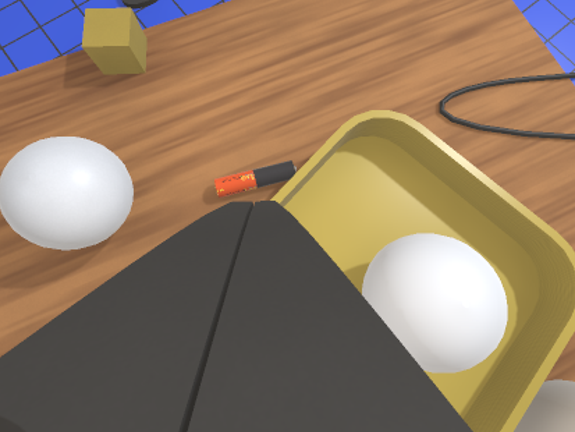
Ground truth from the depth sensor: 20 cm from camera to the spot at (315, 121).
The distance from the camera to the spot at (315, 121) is 20 cm.
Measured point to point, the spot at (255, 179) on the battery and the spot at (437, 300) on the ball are 11 cm apart.
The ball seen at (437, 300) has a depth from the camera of 12 cm.
